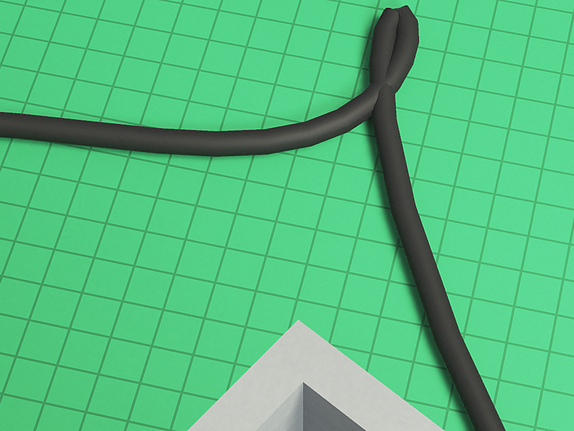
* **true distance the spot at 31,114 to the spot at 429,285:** 103 mm
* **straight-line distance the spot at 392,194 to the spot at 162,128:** 56 mm
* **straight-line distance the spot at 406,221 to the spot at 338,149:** 29 mm
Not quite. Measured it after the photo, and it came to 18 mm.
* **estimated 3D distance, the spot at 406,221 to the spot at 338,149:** 18 mm
